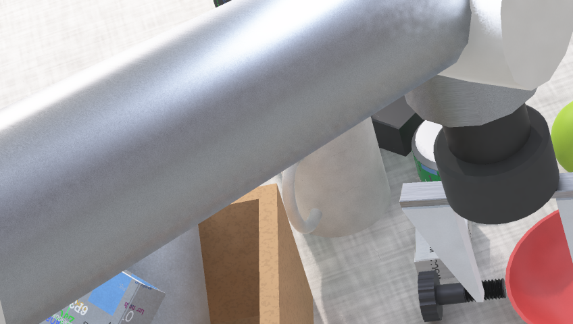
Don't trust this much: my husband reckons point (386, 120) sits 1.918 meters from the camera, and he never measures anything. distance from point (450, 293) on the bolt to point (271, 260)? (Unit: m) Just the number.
0.153
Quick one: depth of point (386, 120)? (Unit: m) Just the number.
1.602
